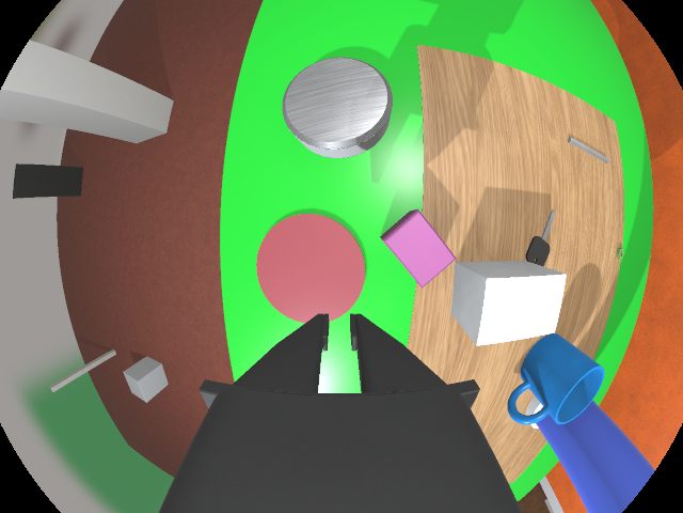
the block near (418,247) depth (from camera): 153 mm.
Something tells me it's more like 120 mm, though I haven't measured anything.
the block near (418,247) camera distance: 153 mm.
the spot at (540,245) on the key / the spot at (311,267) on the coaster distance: 220 mm.
